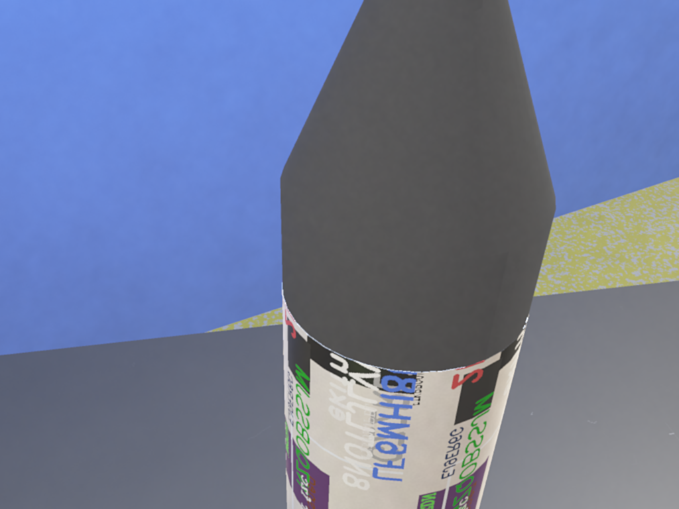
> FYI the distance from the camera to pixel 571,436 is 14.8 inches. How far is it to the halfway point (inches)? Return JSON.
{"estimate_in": 7.4}
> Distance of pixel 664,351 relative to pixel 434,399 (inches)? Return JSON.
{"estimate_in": 12}
